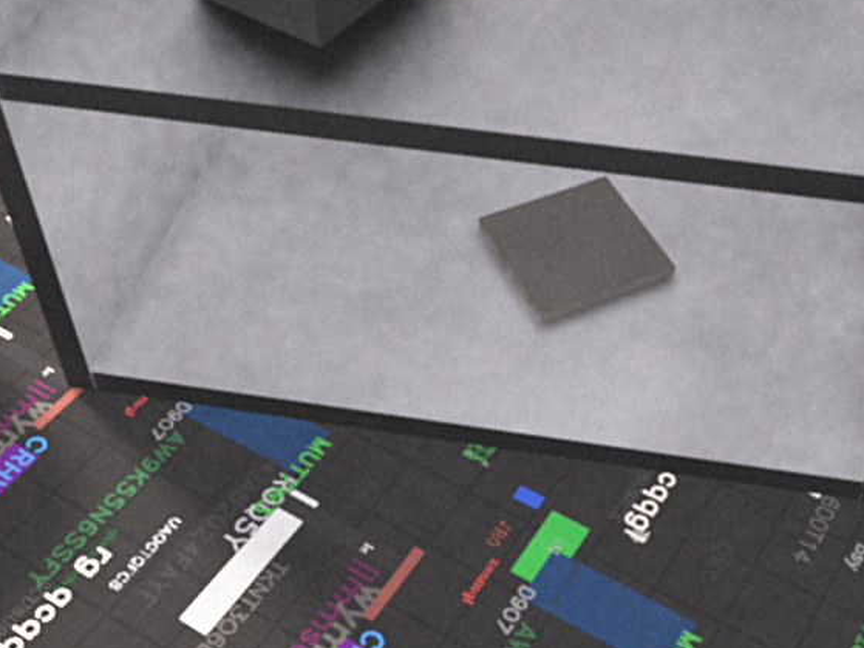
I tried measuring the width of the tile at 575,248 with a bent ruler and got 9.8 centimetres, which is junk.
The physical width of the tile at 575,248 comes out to 6.3 centimetres.
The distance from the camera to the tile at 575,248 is 58.4 centimetres.
